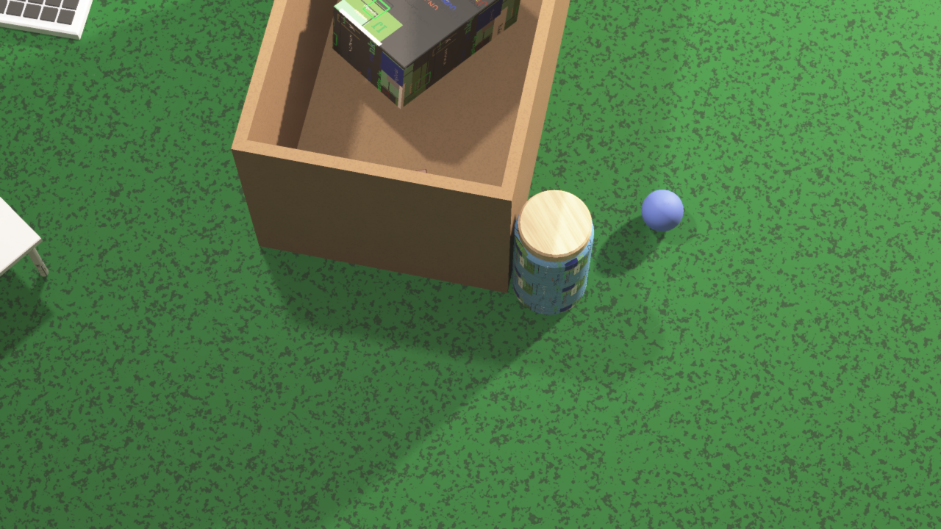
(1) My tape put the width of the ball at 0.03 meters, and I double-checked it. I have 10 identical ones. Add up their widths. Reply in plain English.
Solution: Going by the figure you gave, it's 0.3 meters.
